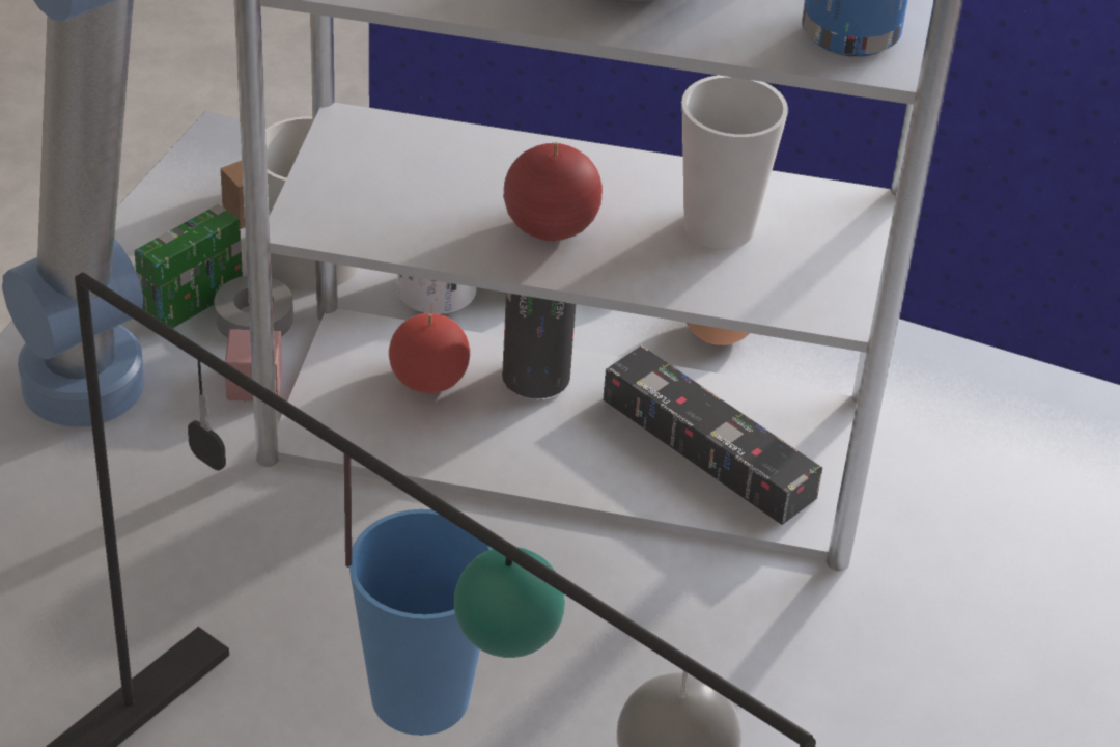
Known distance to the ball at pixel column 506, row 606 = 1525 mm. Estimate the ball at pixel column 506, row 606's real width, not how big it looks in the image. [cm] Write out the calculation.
Distance ≈ 152.5 cm (from the question)
Edges: (459, 581), (549, 639)
Apparent size = √((549 - 459)² + (639 - 581)²) = 107 px
Focal length ≈ 2320 px
True size = distance · apparent size / focal length = 152.5 · 107 / 2320 = 7.0 cm
